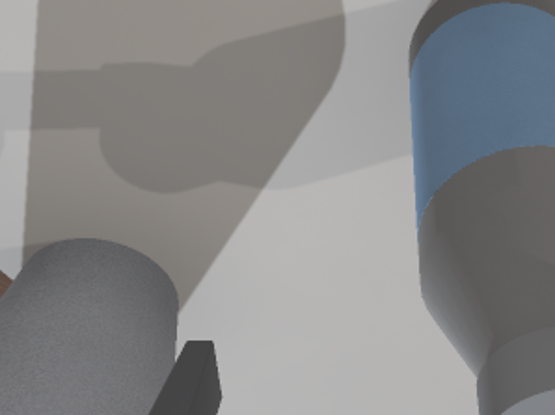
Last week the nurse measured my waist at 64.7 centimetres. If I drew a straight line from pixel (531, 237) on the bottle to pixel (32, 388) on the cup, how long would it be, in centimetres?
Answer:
14.8 cm
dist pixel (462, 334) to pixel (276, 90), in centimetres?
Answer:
11.9 cm
